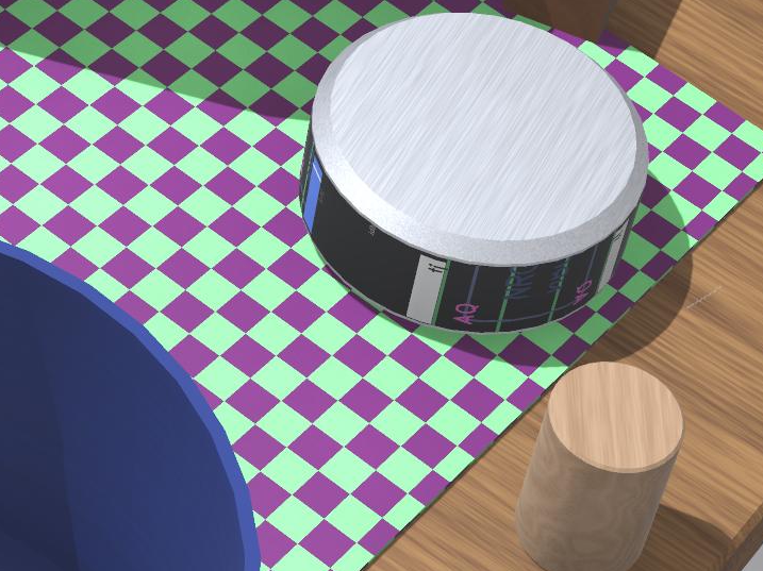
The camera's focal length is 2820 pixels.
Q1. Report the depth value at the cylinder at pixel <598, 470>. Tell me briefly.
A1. It's about 0.623 m away.

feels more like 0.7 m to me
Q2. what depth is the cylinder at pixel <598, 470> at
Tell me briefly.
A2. About 0.623 m from the camera.

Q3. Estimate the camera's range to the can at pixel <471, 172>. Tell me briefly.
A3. The camera is 0.686 m from the can at pixel <471, 172>.

